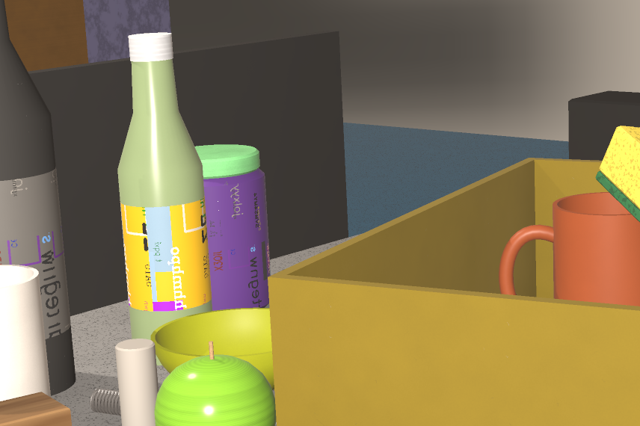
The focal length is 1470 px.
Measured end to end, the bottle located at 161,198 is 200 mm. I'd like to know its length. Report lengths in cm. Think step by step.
True size = 20.0 cm (given)
So the length is 20.0 cm.
